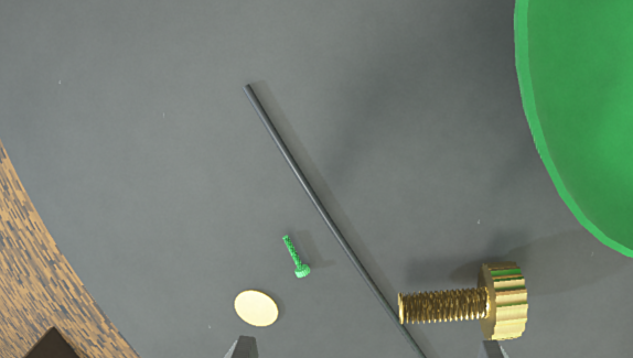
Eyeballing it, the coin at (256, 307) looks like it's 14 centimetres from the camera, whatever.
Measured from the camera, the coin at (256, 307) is 20.7 centimetres away.
